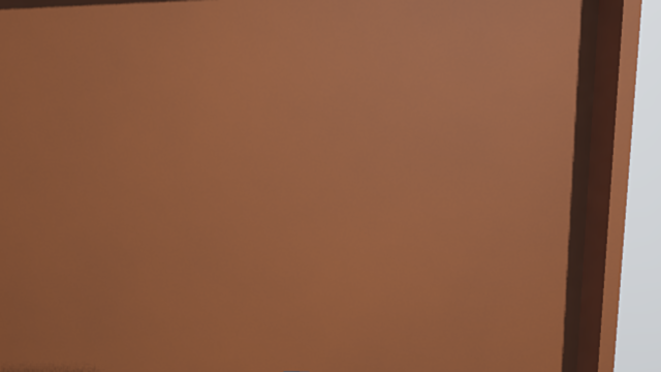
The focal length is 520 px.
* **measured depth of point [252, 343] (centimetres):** 17.7
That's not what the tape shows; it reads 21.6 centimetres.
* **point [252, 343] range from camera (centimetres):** 21.6
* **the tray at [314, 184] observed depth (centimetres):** 20.2
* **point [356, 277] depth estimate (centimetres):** 20.9
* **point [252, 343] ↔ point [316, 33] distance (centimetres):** 12.7
